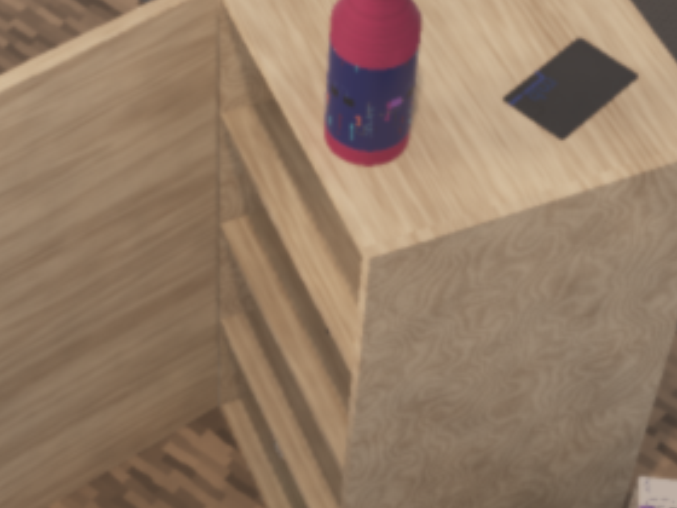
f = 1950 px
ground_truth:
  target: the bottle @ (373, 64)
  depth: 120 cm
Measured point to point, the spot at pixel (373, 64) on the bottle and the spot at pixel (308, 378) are 36 cm apart.
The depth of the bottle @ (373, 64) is 120 cm.
